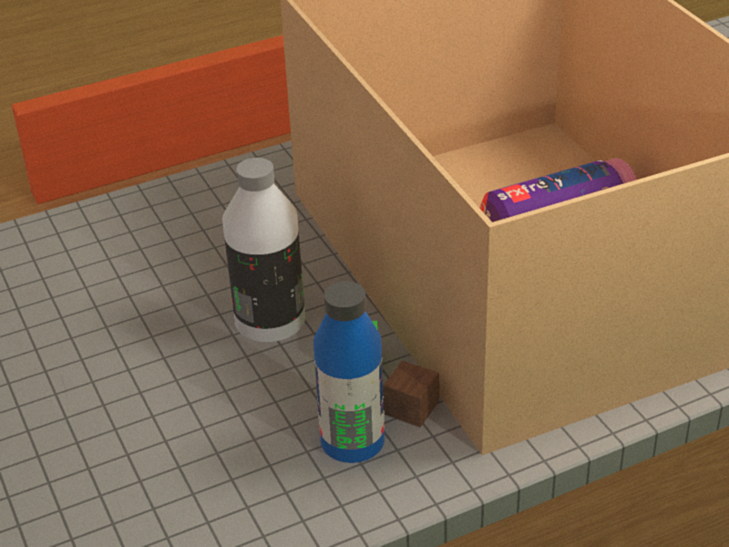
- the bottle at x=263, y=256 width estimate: 6.1 cm
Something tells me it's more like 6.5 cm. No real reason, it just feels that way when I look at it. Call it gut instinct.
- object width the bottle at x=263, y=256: 6.1 cm
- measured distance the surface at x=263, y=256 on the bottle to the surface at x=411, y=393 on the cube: 16.8 cm
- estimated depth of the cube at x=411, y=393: 102.3 cm
